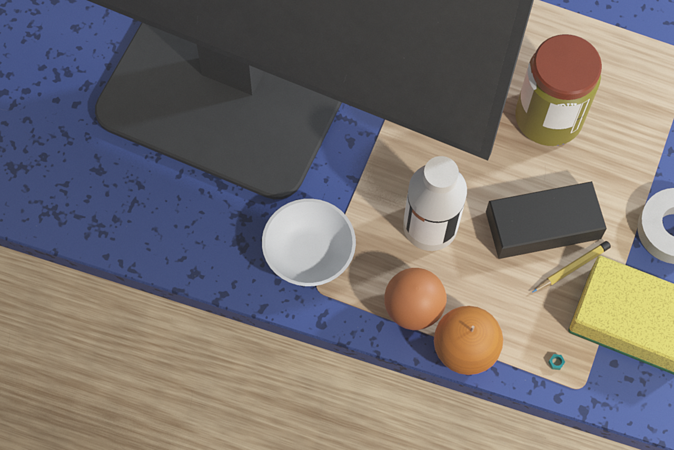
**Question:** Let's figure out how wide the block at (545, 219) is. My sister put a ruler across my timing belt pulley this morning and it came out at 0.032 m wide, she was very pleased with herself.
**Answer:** ~0.05 m

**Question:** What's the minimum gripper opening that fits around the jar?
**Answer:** ~0.07 m

